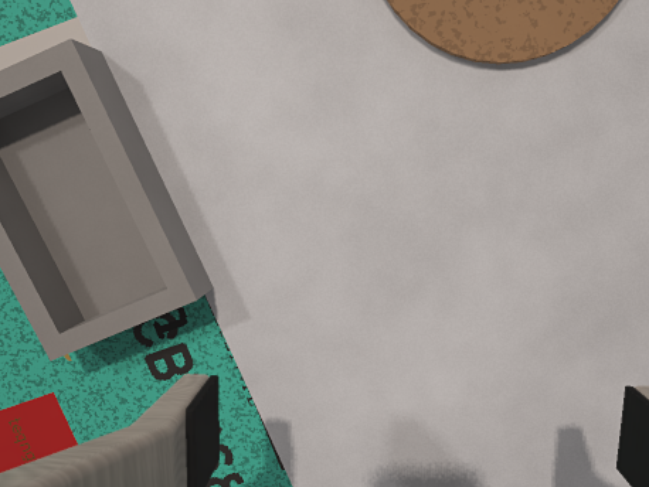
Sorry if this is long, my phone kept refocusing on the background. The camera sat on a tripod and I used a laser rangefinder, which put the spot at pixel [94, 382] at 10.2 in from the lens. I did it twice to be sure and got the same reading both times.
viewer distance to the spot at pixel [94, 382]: 10.2 in.
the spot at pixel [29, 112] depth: 9.5 in.
